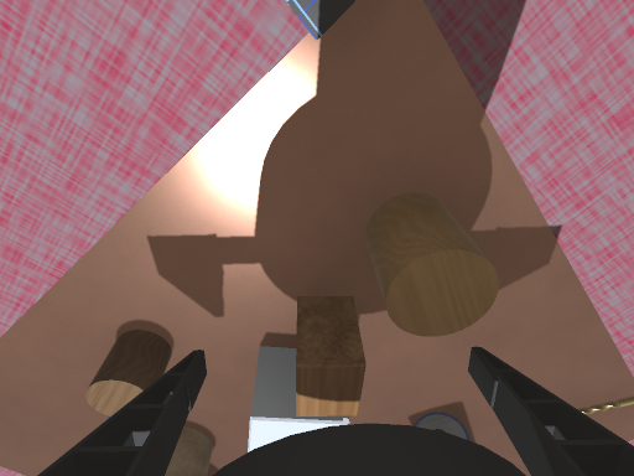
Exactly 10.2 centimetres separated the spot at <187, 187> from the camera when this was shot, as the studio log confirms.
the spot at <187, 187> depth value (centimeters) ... 10.2
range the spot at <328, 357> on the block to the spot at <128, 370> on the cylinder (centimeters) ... 6.8
